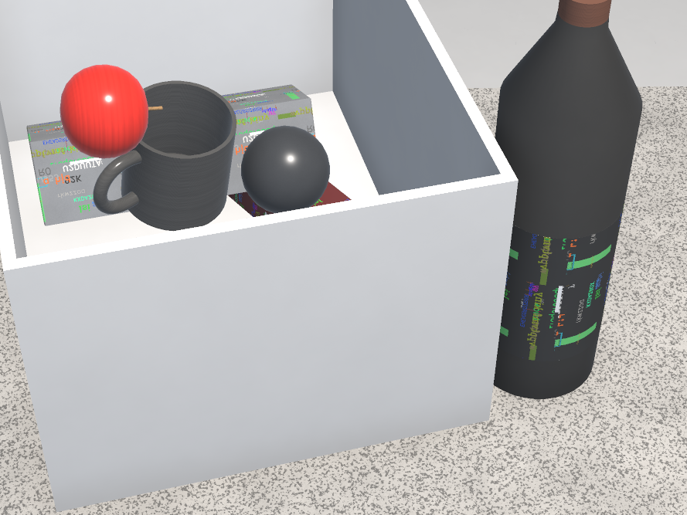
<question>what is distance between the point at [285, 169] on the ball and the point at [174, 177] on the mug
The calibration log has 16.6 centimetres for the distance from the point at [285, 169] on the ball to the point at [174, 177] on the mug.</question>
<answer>16.6 centimetres</answer>
